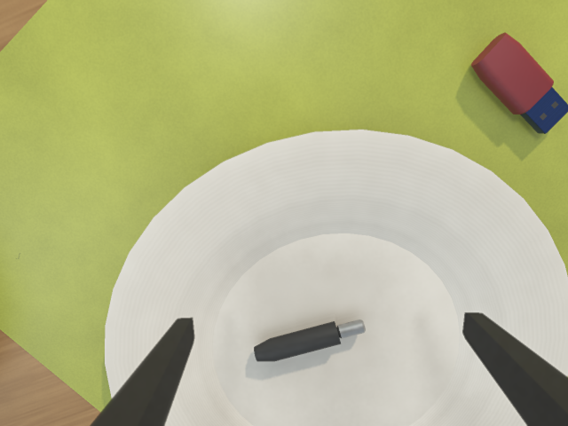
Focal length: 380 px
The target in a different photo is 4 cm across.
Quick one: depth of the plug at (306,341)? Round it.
About 15 cm.

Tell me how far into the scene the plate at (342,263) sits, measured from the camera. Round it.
About 15 cm.

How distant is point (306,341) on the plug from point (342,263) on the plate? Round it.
About 3 cm.

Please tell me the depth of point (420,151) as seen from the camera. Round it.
About 13 cm.

